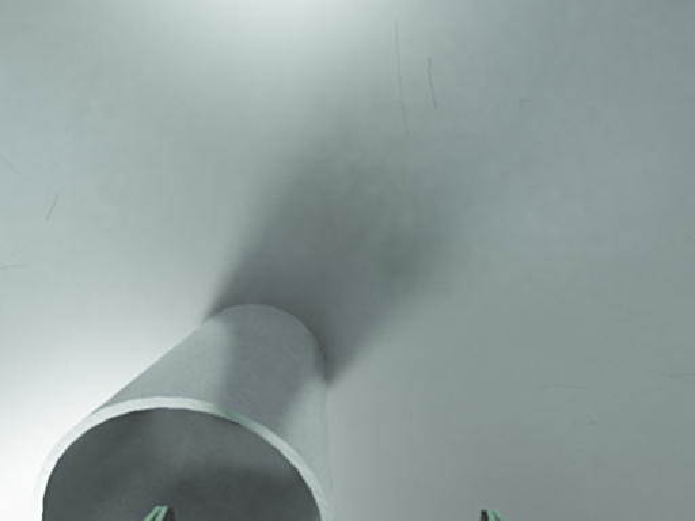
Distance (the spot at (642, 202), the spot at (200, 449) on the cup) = 21 cm.
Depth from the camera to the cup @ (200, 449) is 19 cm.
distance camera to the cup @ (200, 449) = 19 cm.
